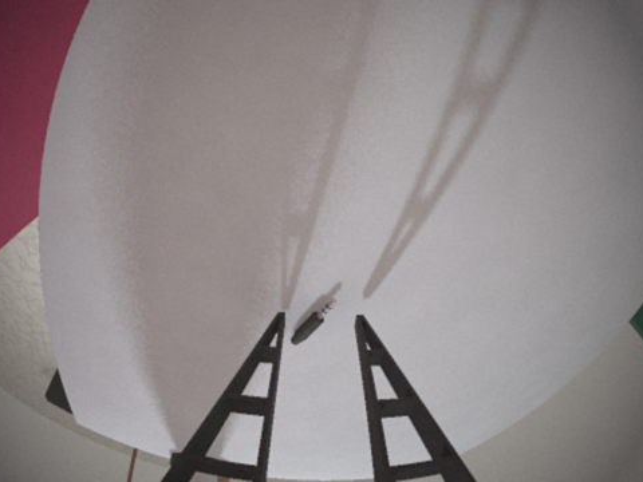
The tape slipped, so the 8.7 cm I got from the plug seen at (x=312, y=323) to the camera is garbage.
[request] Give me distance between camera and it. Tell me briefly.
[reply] The plug seen at (x=312, y=323) has a depth from the camera of 13.8 cm.
